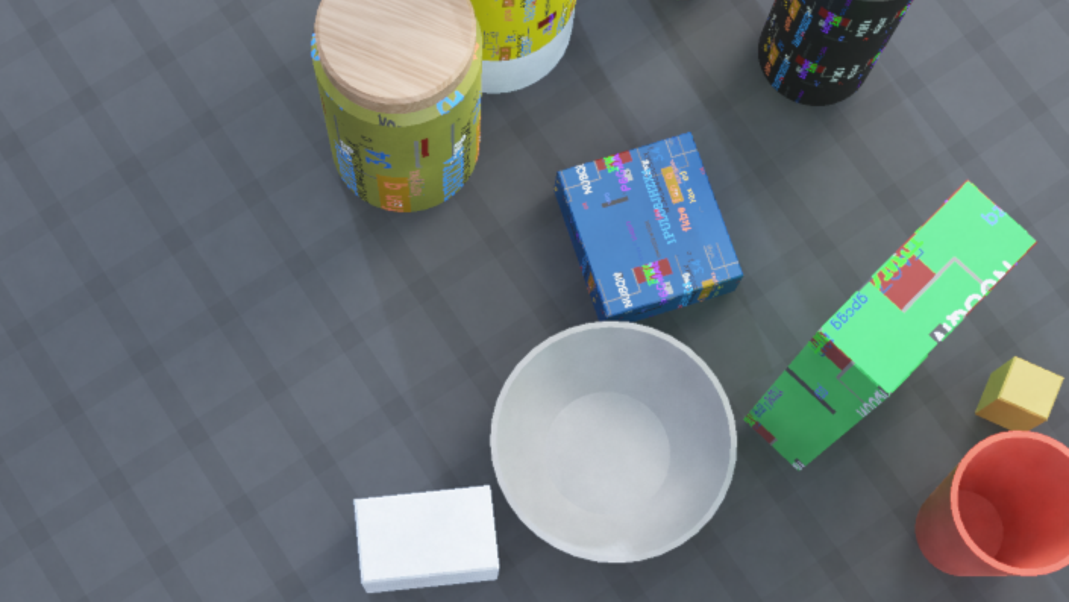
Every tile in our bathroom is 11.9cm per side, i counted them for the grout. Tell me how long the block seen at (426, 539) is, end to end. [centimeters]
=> Somewhere around 6.6cm.
